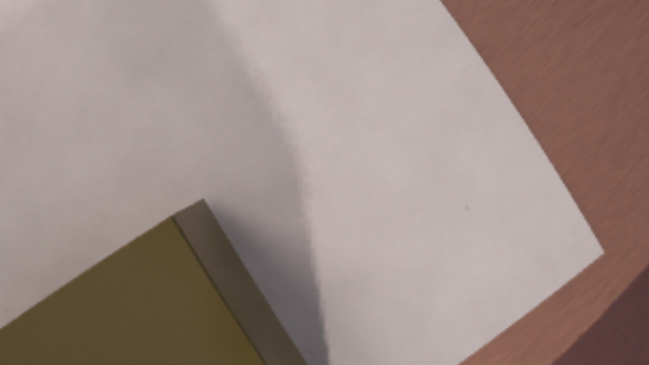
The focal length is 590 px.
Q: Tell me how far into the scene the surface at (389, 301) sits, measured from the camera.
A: approx. 241 millimetres
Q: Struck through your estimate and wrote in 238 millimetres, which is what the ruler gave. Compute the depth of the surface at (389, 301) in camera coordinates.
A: 238 millimetres
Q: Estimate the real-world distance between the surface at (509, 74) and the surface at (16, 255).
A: approx. 226 millimetres
